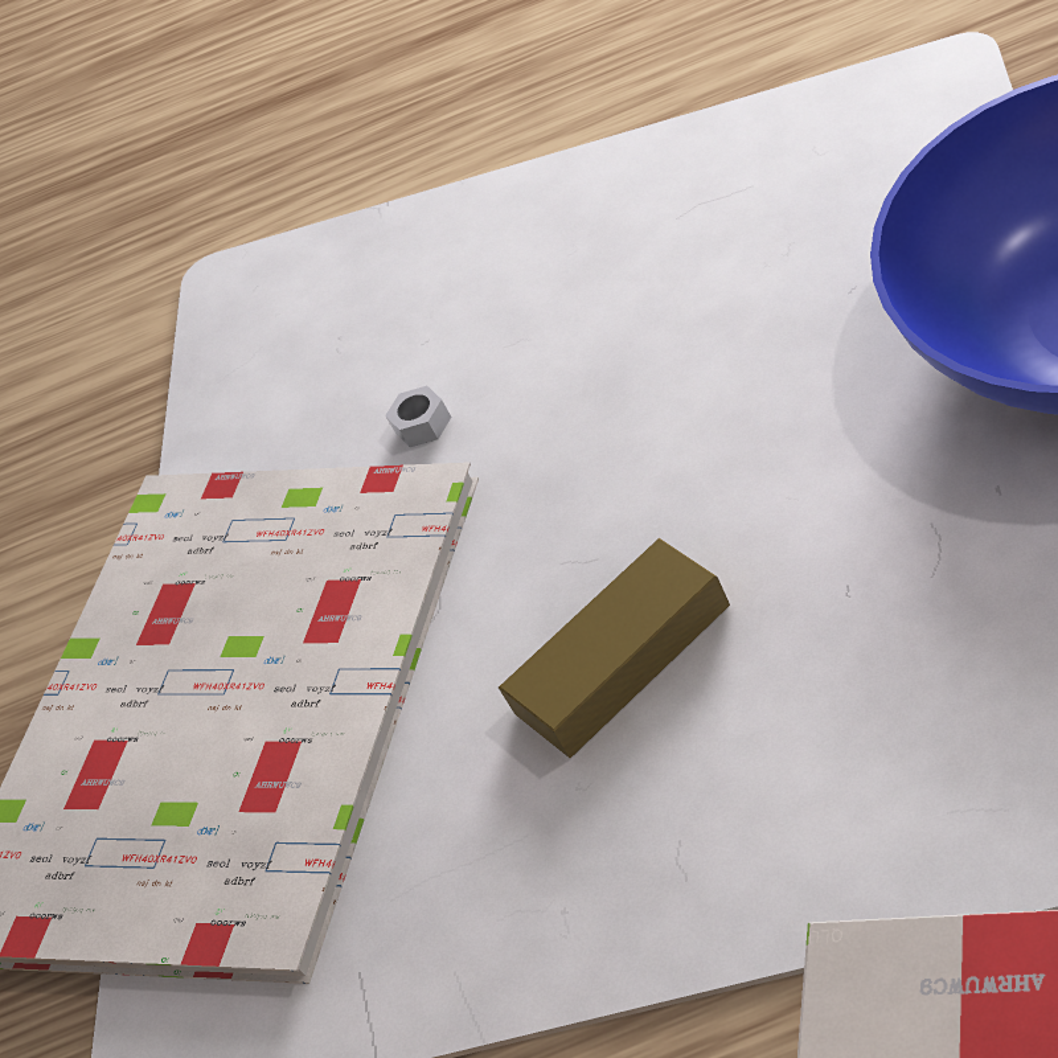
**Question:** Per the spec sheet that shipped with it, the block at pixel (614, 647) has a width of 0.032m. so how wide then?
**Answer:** 0.032m wide.

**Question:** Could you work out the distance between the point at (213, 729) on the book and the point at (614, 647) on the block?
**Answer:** 0.142m

